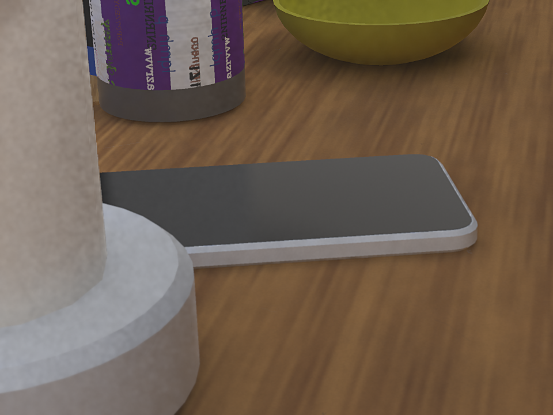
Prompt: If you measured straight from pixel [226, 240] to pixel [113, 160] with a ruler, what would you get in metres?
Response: 0.112m.

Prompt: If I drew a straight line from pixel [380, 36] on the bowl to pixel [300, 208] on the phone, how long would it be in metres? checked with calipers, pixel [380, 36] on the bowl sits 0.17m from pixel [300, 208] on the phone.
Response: 0.17m.

